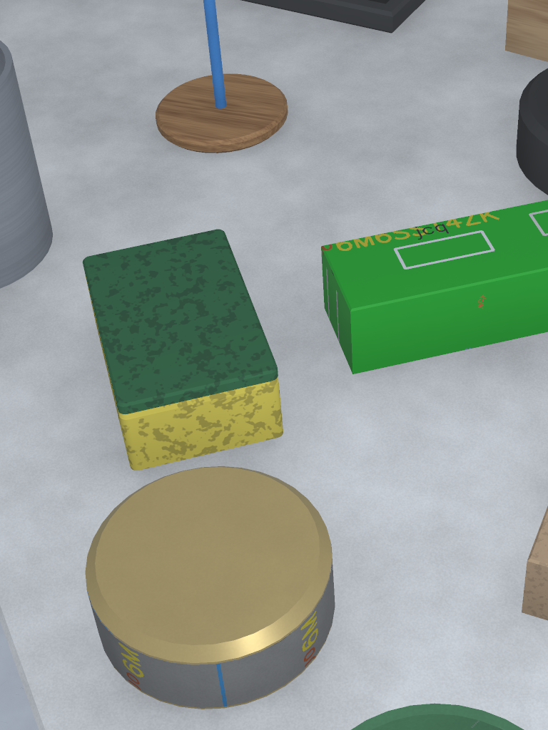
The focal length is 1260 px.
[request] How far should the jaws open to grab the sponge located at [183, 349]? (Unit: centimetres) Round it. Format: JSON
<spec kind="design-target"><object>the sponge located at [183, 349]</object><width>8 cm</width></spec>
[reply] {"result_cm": 6}
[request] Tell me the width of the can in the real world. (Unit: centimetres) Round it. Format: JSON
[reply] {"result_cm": 8}
